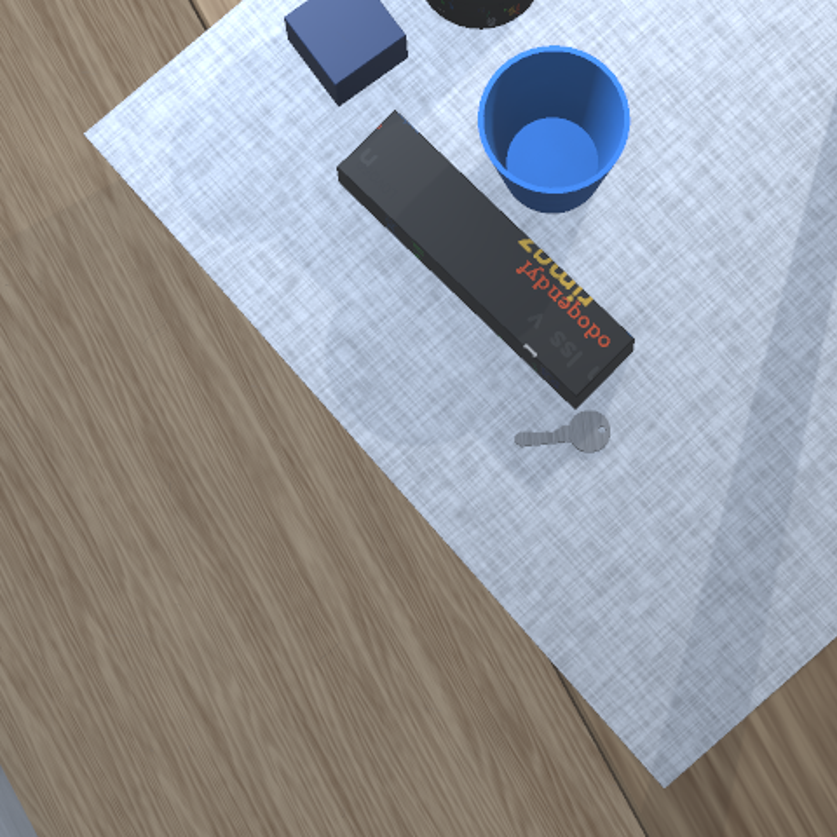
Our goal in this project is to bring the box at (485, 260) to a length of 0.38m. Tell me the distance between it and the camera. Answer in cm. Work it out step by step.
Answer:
Physical size: about 18.5 cm
Edges: (363, 142), (608, 377)
Apparent size = sqrt((608 - 363)^2 + (377 - 142)^2) = 339 px
Focal length: about 4450 px
Depth = focal length * physical size / apparent size = 4450 * 18.5 / 339 = 242.8 cm
